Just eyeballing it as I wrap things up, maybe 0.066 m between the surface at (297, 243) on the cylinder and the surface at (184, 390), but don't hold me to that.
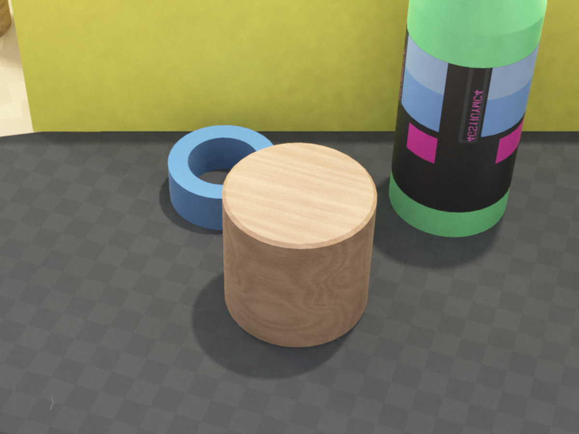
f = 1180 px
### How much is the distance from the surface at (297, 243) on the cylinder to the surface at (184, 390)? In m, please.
0.076

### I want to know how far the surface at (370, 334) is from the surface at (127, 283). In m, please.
0.105

